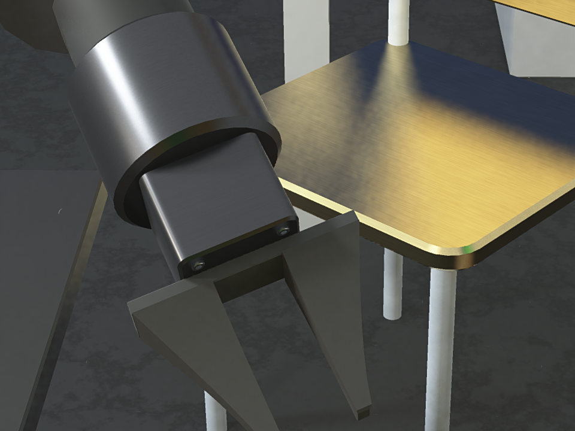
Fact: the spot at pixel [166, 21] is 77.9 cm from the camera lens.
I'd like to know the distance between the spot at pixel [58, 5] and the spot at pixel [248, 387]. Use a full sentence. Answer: A straight line from the spot at pixel [58, 5] to the spot at pixel [248, 387] would be 25.8 cm long.
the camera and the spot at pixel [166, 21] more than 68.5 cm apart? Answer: Yes.
